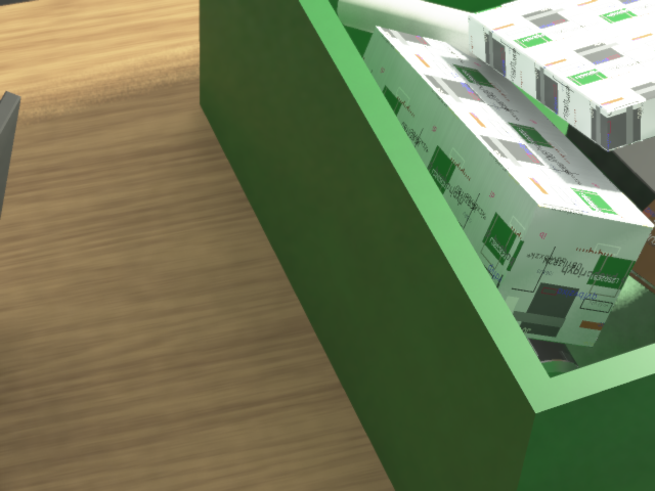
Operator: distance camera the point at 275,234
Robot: 108.9cm
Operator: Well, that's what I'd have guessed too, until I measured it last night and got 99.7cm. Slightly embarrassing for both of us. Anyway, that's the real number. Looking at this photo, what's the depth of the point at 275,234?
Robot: 99.7cm
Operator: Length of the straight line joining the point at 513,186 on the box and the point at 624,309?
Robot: 21.3cm
